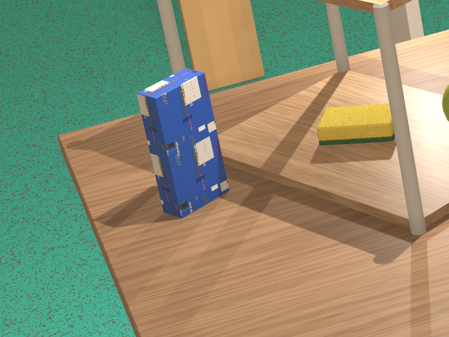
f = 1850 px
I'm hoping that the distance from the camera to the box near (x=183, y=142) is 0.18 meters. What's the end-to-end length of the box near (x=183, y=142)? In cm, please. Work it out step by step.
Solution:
Depth: about 242.0 cm
Opposite edges: (169, 76), (198, 208)
Apparent size = sqrt((198 - 169)^2 + (208 - 76)^2) = 135 px
True size = depth * apparent size / focal length = 242.0 * 135 / 1850 = 17.7 cm
